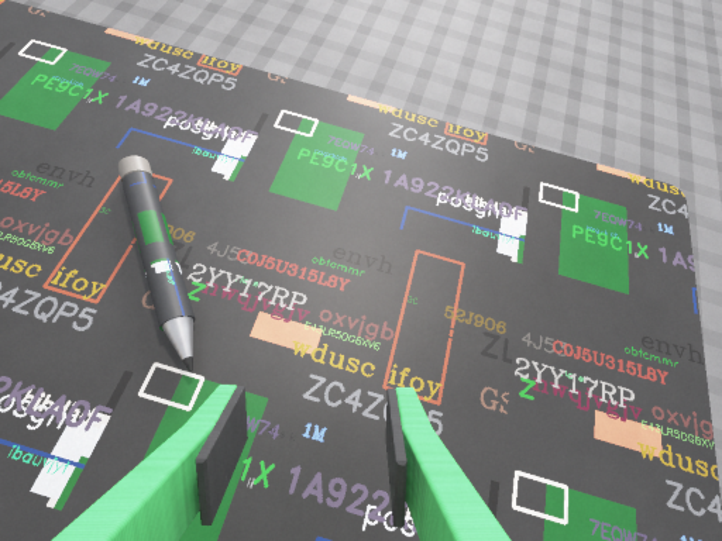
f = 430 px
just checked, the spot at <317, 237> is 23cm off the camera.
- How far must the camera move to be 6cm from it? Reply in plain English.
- Going by the figure you gave, it's 17cm.
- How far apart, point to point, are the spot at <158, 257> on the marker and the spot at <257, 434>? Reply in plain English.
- The segment joining the spot at <158, 257> on the marker and the spot at <257, 434> has a length of 9.3cm.
